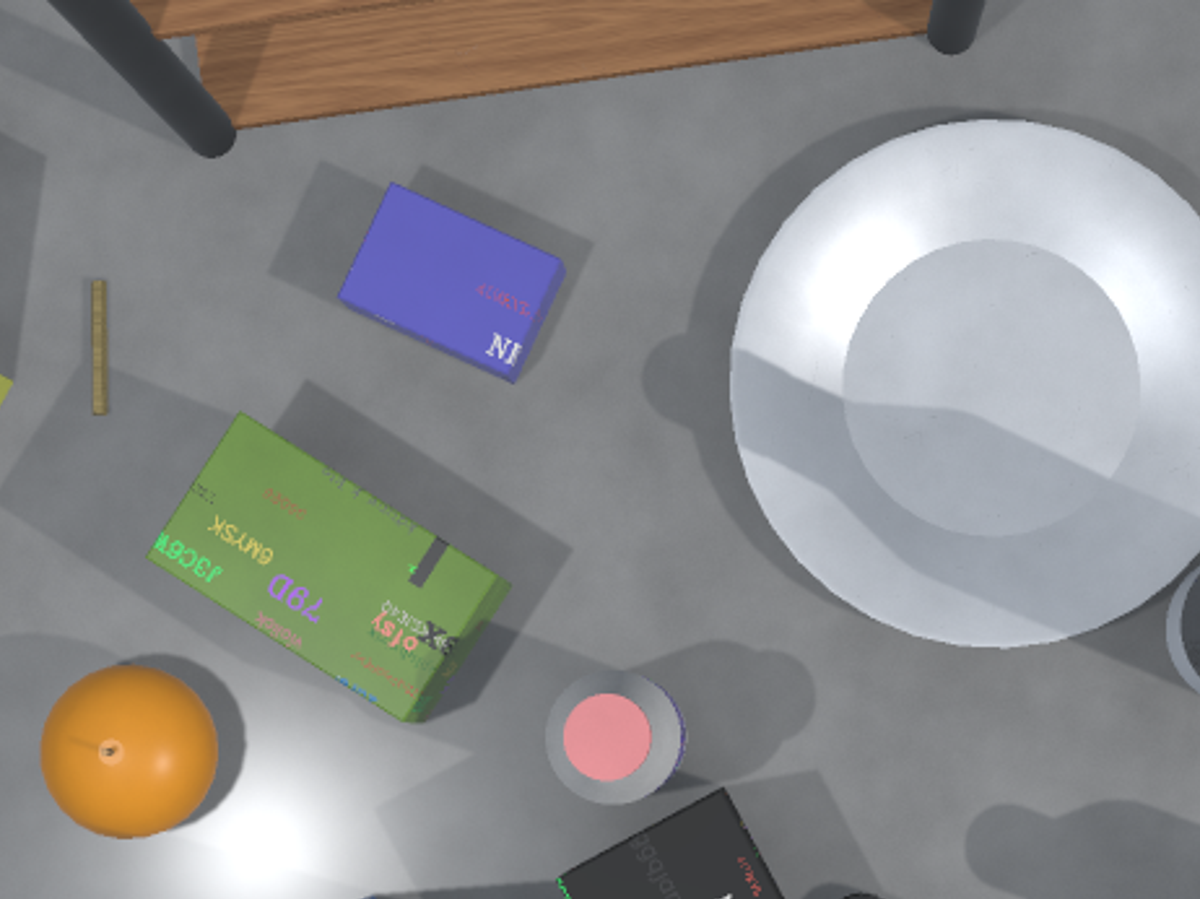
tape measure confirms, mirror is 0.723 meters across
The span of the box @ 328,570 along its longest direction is 0.118 meters.
